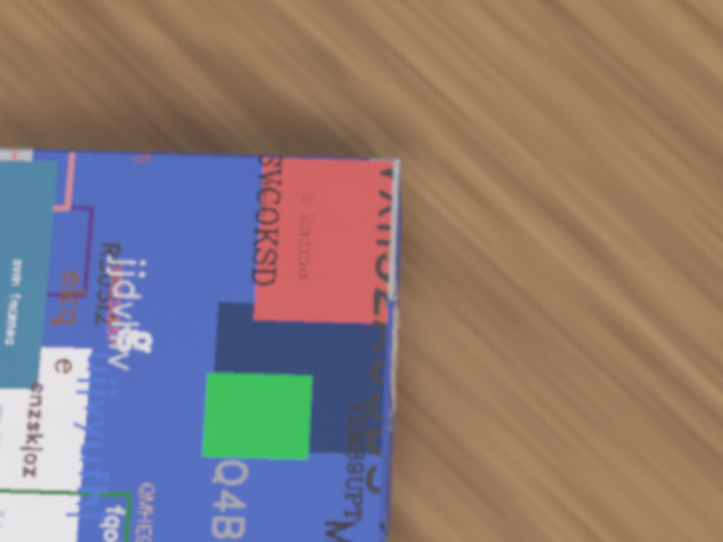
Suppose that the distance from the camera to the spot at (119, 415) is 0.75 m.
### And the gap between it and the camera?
0.75 m

